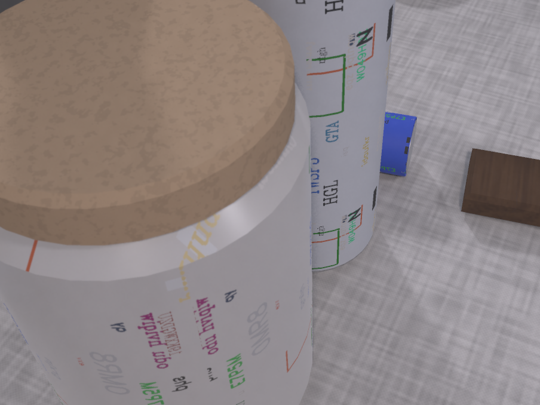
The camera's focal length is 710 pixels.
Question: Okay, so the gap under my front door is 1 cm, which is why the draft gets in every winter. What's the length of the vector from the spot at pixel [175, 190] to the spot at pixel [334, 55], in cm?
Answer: 8.1

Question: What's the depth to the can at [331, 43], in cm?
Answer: 19.3

